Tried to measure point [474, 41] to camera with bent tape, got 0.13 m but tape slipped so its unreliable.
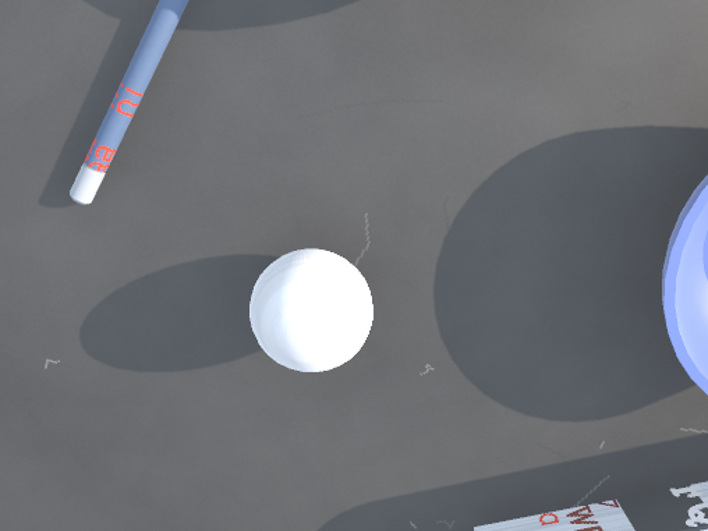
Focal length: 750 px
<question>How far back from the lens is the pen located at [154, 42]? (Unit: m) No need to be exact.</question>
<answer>About 0.21 m.</answer>
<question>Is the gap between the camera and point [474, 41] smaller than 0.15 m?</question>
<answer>No.</answer>
